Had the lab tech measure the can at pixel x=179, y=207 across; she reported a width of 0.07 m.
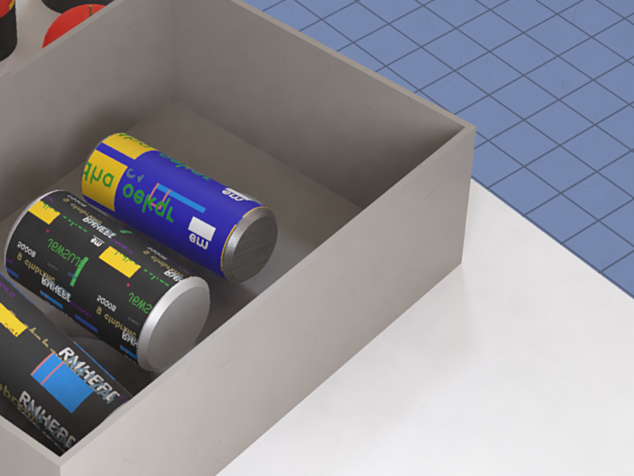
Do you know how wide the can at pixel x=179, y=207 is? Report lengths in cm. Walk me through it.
True span = 7.0 cm (as stated)
Answer: 7.0 cm
